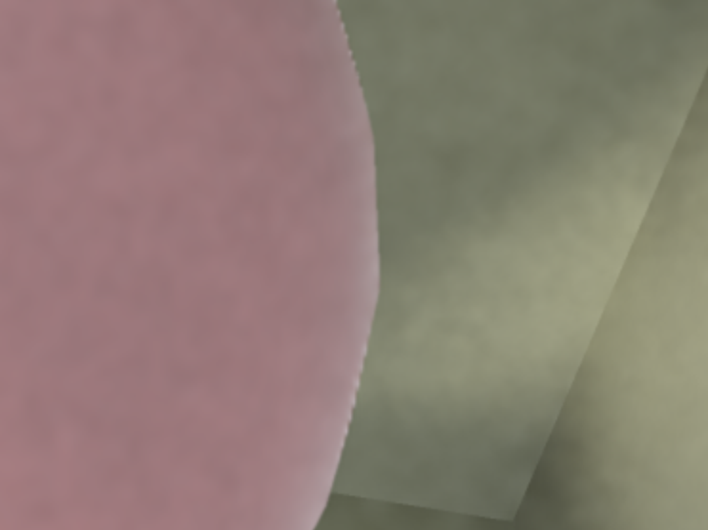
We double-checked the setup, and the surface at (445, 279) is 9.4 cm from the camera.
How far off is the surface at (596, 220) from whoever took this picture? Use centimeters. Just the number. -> 9.2
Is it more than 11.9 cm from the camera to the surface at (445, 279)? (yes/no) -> no
